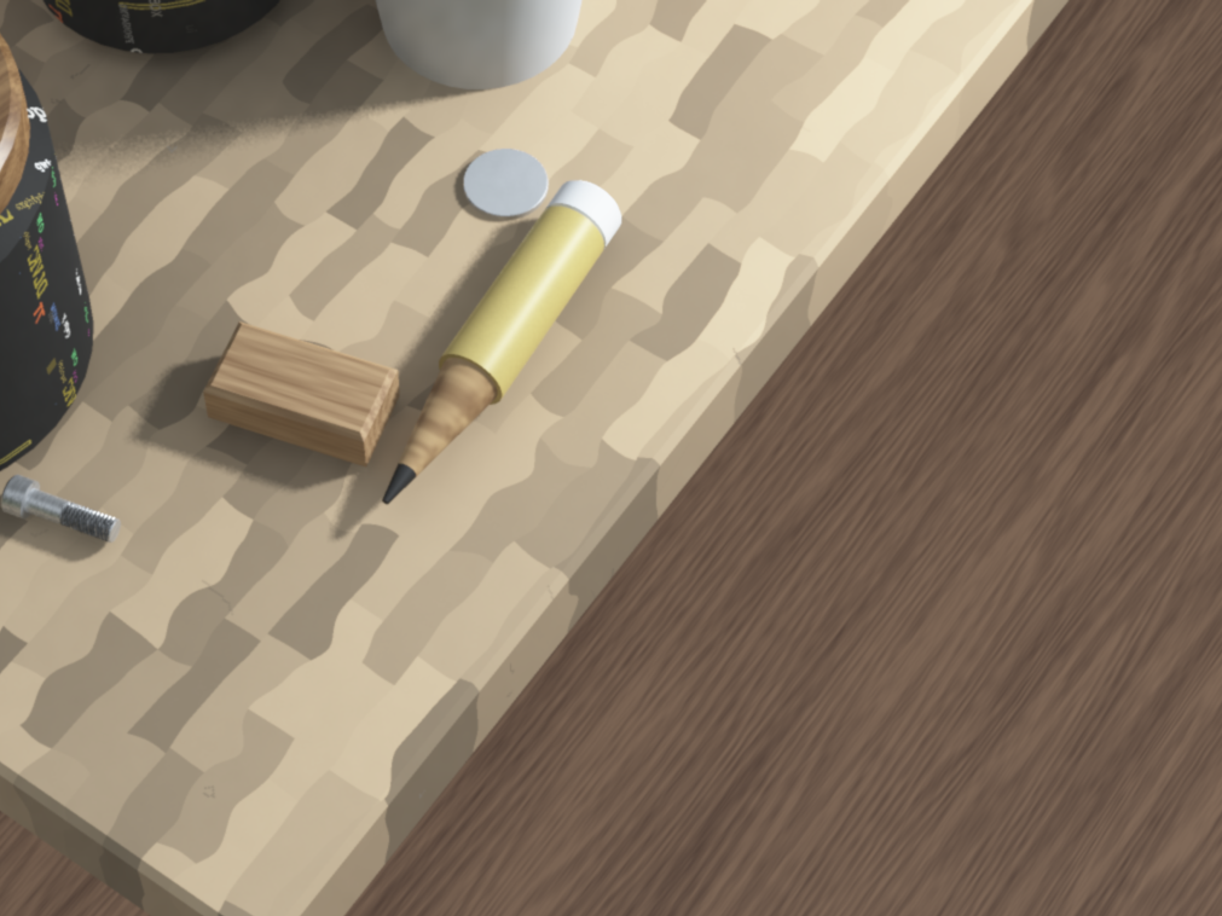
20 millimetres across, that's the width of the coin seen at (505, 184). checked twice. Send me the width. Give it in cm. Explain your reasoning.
True size = 2.0 cm (as stated)
So the width is 2.0 cm.
